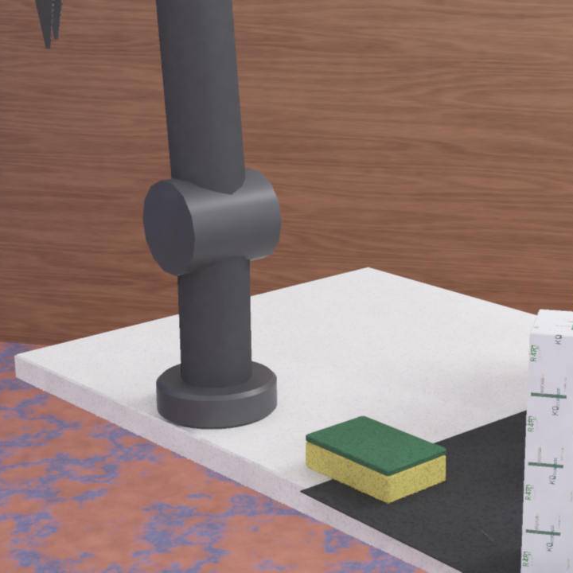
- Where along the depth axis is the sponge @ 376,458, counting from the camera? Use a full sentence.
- The sponge @ 376,458 sits 1.23 meters from the camera.
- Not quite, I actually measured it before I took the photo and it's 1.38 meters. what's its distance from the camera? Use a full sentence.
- The distance from the camera to the sponge @ 376,458 is 1.38 meters.
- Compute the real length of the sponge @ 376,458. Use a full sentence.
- The span of the sponge @ 376,458 along its longest direction is 0.14 meters.
